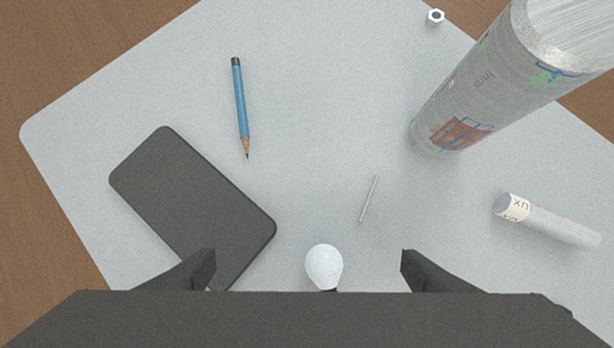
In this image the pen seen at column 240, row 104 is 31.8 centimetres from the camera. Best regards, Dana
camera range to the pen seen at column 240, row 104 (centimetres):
31.8
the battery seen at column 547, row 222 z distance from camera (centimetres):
25.5
